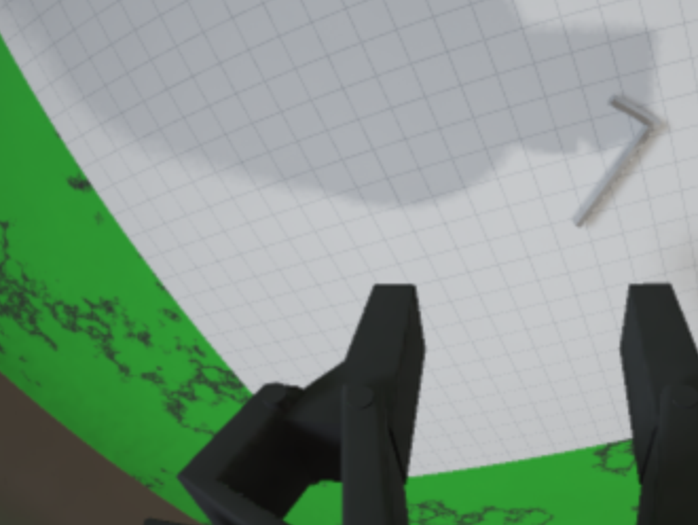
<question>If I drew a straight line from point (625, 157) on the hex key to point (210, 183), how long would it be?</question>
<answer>Approximately 13.1 cm</answer>
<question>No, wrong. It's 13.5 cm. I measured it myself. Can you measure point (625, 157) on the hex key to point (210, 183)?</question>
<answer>13.5 cm</answer>
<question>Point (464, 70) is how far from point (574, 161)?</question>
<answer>Approximately 4.4 cm</answer>
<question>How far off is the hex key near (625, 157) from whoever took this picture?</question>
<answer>Approximately 16.9 cm</answer>
